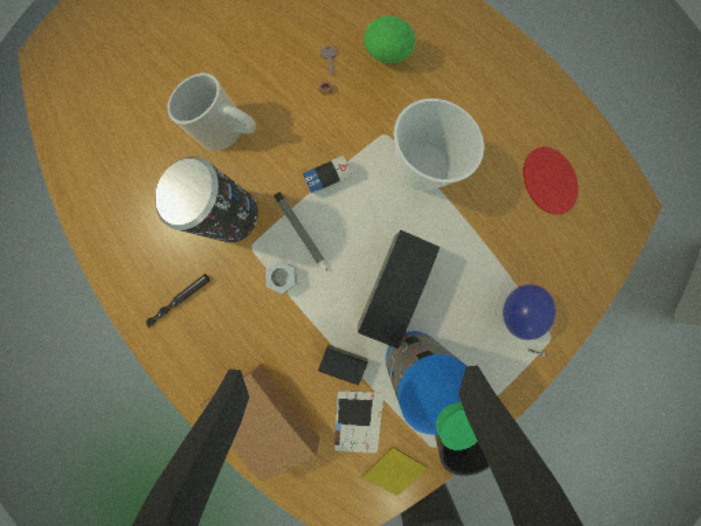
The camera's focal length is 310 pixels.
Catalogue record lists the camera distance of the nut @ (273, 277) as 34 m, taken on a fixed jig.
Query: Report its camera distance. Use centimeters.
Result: 34 m can't be right. It looks like about 34 cm.
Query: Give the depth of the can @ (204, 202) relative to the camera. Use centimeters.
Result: approximately 22.9 cm
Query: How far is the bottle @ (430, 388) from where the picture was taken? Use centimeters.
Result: approximately 20.2 cm
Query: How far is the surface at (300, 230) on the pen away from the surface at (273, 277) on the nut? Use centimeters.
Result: approximately 6.1 cm
